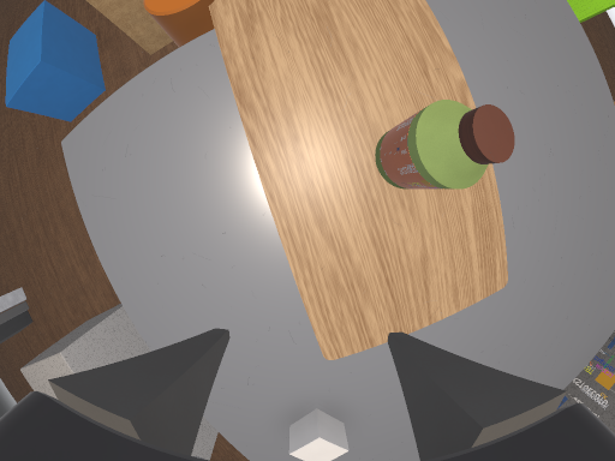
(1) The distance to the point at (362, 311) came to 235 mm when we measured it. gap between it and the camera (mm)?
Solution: 235 mm
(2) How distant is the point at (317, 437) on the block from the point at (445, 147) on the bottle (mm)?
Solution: 276 mm
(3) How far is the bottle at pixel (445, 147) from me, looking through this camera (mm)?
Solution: 119 mm
